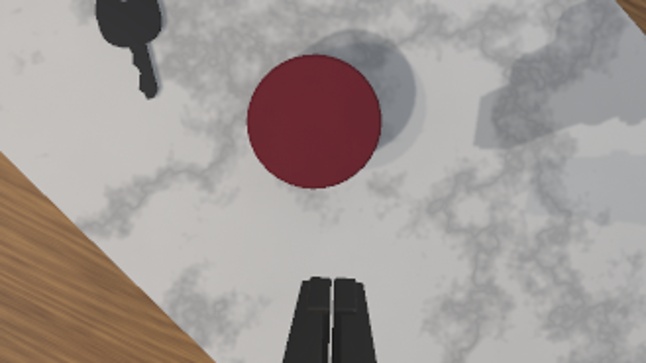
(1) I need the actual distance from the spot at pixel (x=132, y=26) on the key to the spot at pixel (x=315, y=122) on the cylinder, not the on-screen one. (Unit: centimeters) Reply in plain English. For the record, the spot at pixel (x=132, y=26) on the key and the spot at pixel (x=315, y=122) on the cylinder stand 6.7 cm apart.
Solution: From the spot at pixel (x=132, y=26) on the key to the spot at pixel (x=315, y=122) on the cylinder it is 6.7 cm.
